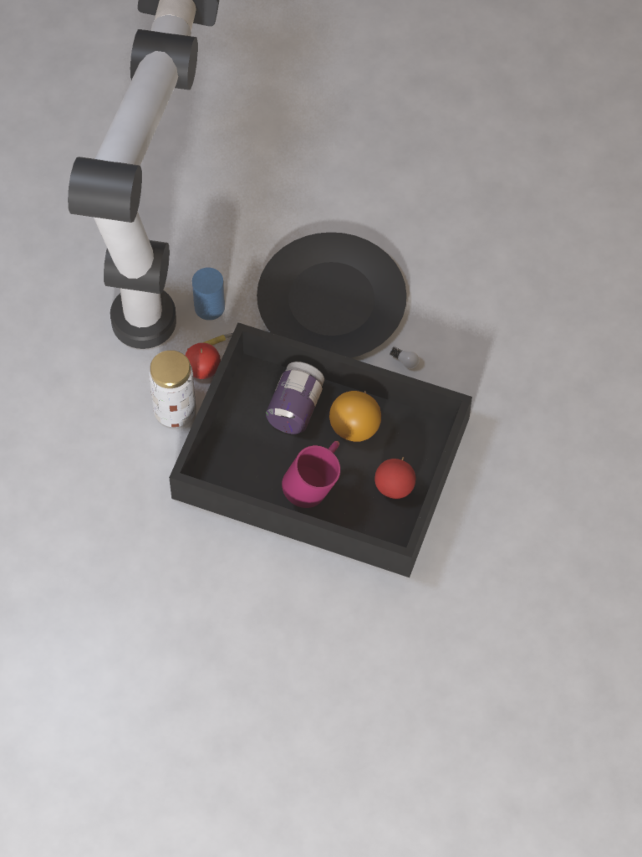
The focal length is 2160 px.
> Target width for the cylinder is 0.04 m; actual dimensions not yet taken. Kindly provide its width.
Approximately 0.05 m.
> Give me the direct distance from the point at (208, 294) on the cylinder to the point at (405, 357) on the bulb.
It's about 0.34 m.
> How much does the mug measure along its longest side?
It comes to about 0.12 m.
